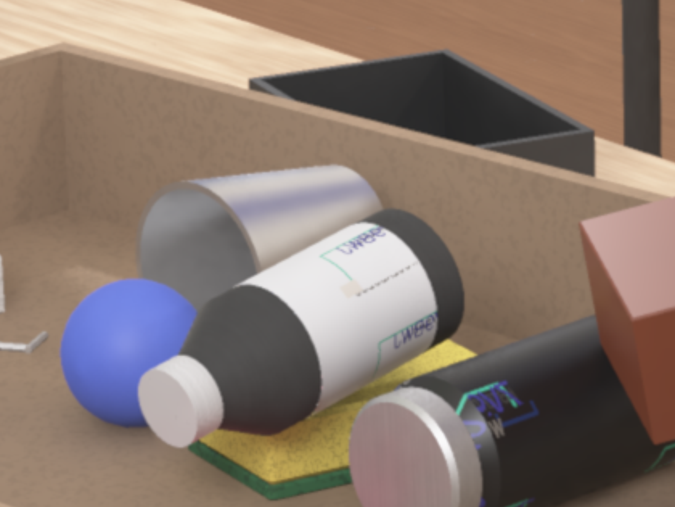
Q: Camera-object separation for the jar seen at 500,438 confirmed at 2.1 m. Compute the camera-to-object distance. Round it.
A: 2.1 m
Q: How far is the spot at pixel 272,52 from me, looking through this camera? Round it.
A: 2.9 m
